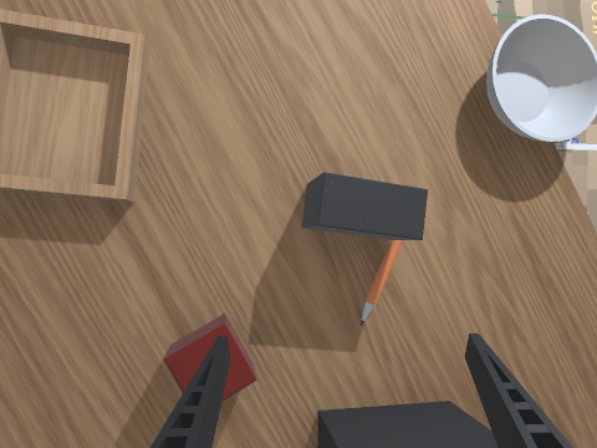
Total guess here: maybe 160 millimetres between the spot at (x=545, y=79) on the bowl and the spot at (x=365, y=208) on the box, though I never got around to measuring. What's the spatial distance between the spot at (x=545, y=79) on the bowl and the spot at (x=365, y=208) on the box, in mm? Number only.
207
